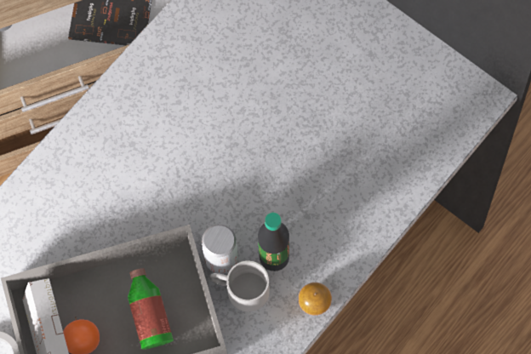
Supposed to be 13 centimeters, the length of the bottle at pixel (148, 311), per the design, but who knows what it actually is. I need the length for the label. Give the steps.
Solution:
Depth ≈ 338.4 cm
Edges: (137, 270), (157, 345)
Span in the image = √((157 − 137)² + (345 − 270)²) = 78 px
Focal length ≈ 1760 px
True span = depth × span in the image / focal length = 338.4 × 78 / 1760 = 15.0 cm
